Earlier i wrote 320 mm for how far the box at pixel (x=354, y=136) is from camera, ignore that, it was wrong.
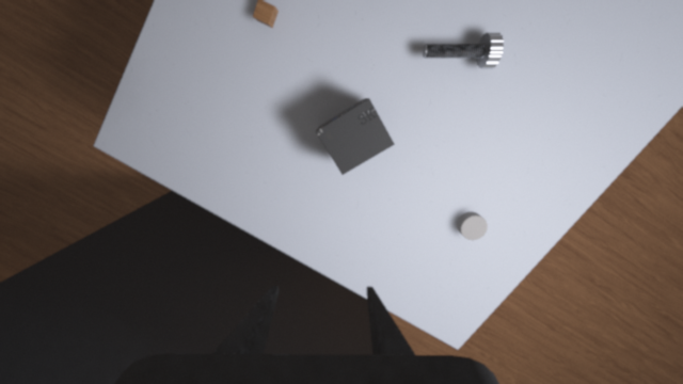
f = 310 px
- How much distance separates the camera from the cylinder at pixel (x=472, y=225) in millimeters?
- 526 mm
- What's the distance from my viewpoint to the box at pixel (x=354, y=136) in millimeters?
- 410 mm
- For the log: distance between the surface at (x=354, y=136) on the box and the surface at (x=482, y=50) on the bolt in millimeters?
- 224 mm
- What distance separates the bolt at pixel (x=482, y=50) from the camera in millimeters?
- 438 mm
